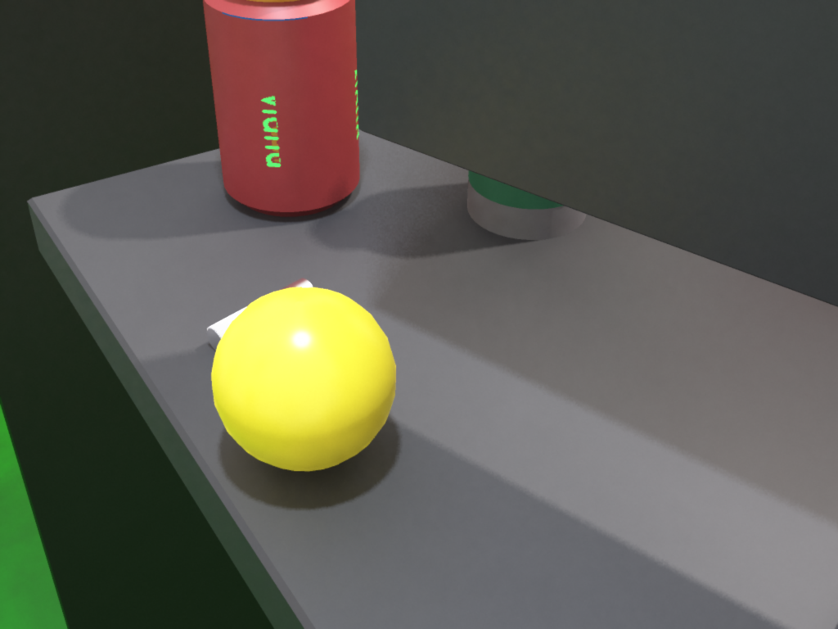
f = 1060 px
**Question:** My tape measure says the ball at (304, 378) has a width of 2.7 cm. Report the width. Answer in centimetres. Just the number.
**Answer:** 2.7

